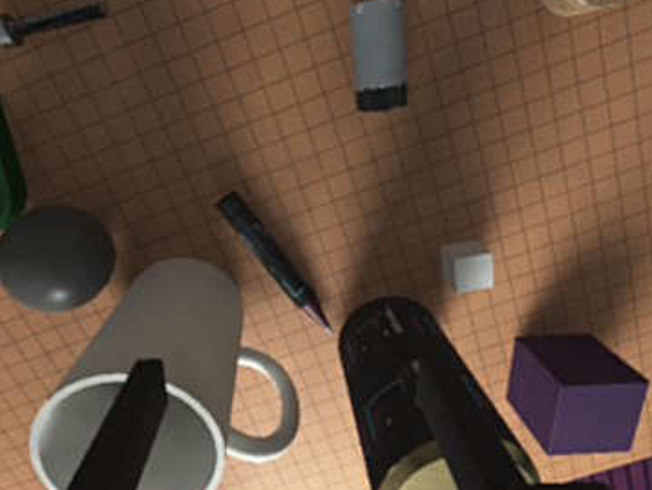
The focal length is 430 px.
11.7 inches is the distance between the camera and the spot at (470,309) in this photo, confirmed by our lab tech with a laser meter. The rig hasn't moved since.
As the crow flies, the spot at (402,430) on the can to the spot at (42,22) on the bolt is 10 inches.
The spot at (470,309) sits 11.7 inches from the camera.
